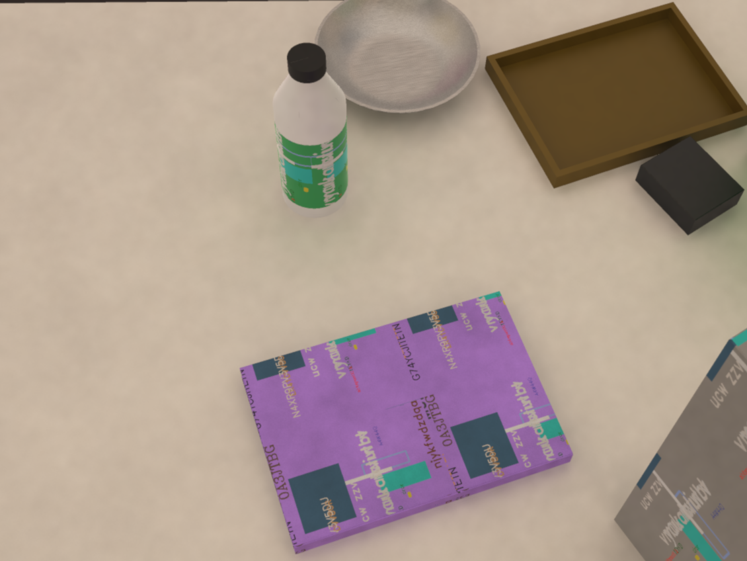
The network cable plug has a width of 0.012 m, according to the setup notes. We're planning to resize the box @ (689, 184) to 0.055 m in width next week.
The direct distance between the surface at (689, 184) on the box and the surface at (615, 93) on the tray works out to 0.135 m.
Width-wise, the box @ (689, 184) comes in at 0.078 m.
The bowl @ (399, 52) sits 1.067 m from the camera.
